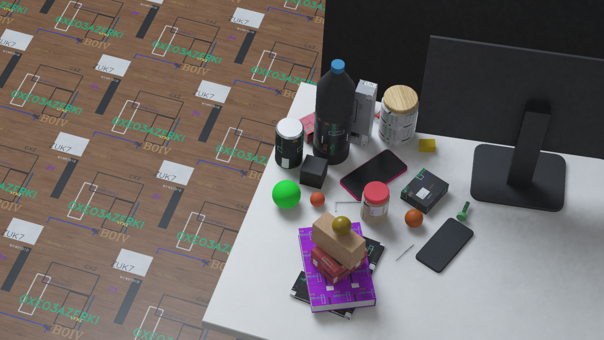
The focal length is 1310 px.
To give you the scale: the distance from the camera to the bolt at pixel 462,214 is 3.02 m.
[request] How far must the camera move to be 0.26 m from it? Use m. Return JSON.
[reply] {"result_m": 2.76}
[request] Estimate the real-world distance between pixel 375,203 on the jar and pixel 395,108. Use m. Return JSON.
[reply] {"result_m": 0.25}
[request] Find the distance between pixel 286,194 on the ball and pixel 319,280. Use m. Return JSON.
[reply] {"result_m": 0.23}
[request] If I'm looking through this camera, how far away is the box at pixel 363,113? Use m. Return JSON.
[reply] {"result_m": 3.06}
